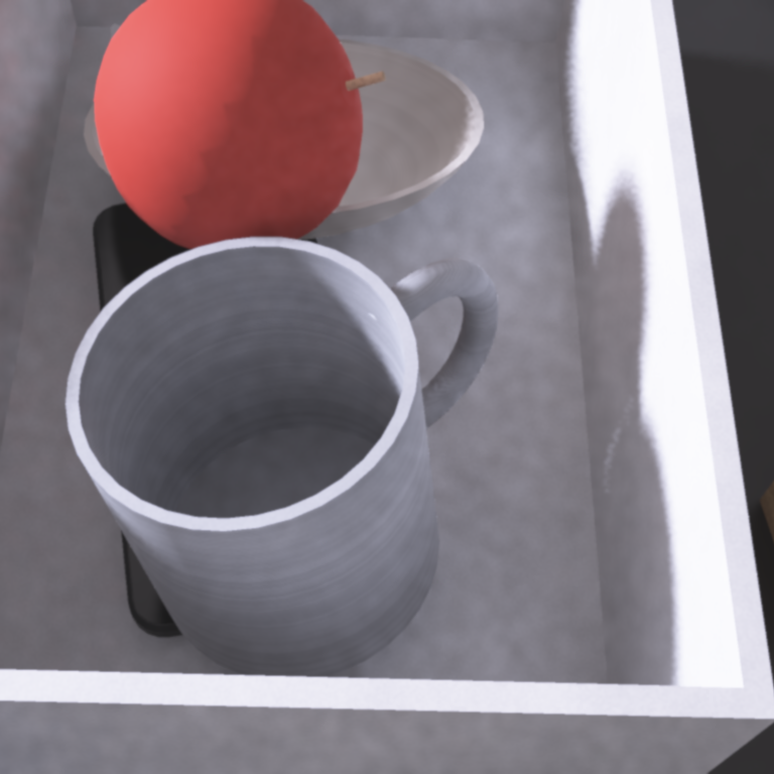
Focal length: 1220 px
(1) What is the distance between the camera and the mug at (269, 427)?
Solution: Approximately 377mm
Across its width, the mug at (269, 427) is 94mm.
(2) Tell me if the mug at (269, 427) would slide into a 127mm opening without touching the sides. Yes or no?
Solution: Yes
